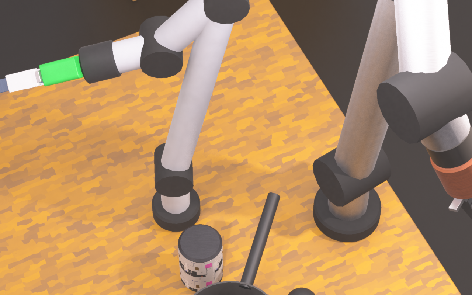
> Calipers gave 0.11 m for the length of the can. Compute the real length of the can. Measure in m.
0.11 m.
